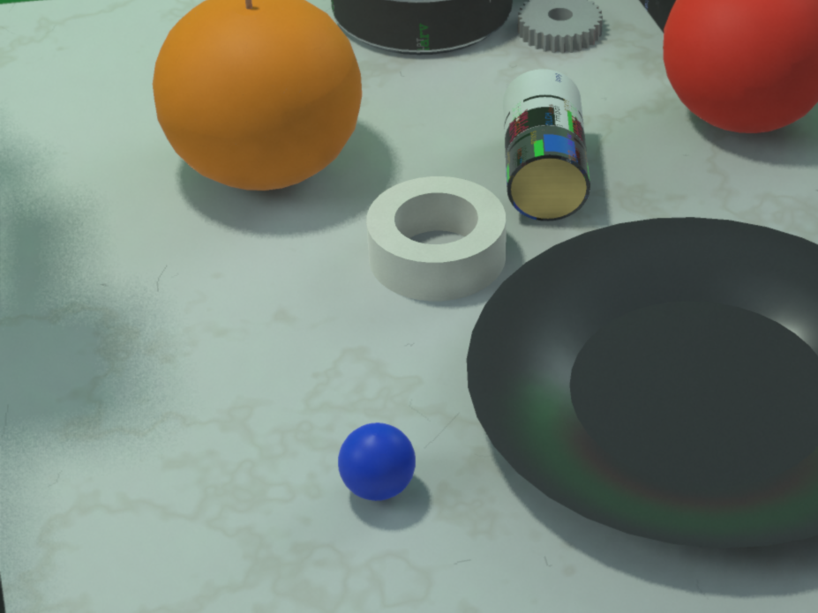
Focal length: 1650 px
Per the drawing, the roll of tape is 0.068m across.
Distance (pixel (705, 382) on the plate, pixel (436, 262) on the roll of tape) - 0.143m.
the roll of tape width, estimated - 0.068m.
